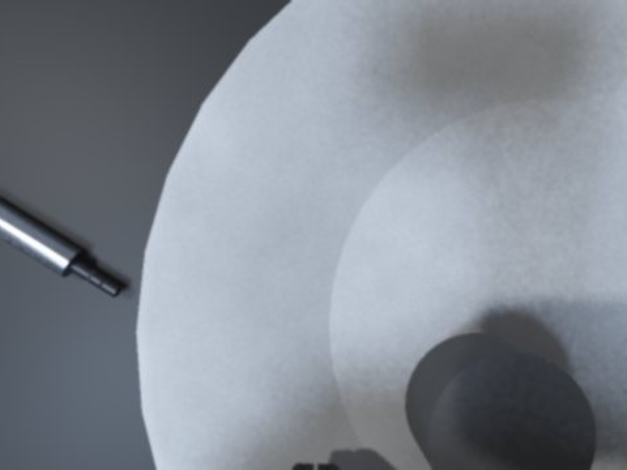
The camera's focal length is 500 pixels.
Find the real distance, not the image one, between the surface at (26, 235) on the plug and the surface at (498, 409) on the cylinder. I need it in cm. 12.1cm.
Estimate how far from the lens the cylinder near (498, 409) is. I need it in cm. 11cm.
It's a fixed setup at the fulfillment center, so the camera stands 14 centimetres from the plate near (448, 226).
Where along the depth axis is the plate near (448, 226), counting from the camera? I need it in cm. 14cm.
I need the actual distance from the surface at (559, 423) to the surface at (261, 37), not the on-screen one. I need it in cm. 11.7cm.
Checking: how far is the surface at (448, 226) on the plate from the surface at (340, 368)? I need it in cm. 5cm.
